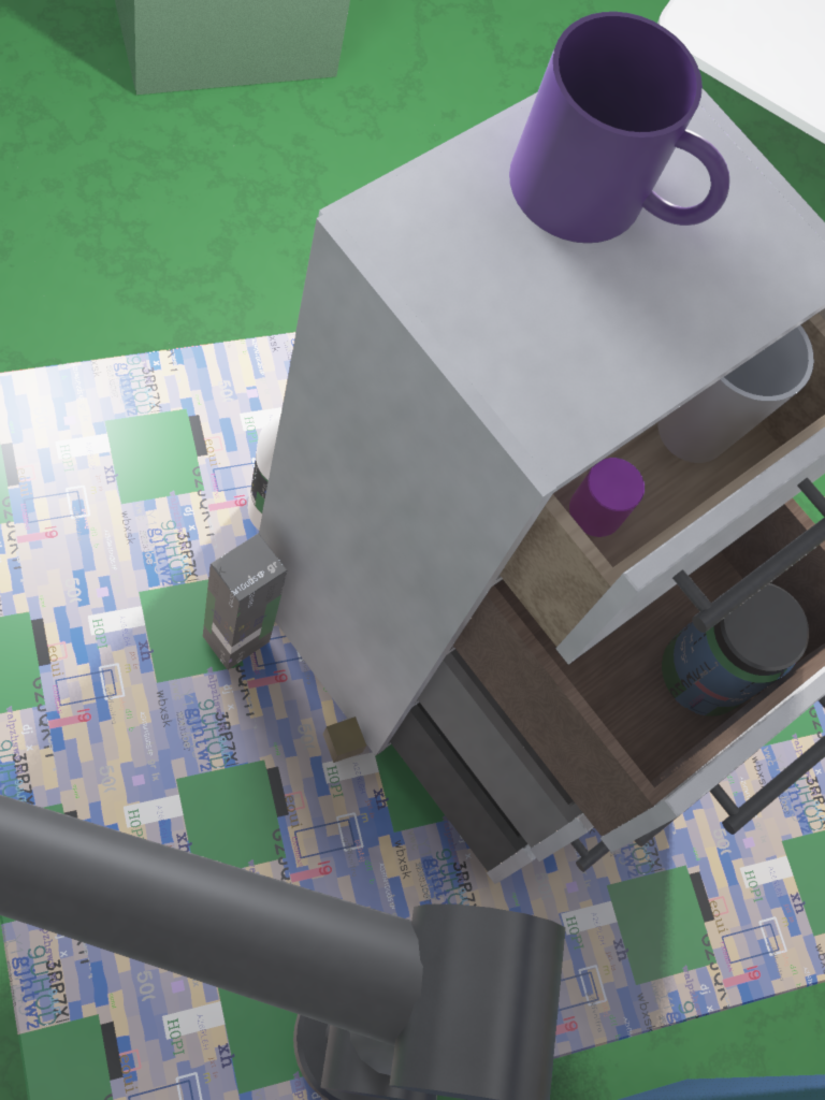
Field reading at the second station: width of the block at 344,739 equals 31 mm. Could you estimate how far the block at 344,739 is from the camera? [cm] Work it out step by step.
Physical size = 3.1 cm, as given
Endpoints: (328, 745), (361, 733)
Size in pixels = sqrt((361 - 328)^2 + (745 - 733)^2) = 35 px
Focal length ≈ 1380 px
Depth = focal length * physical size / size in pixels = 1380 * 3.1 / 35 = 122.2 cm
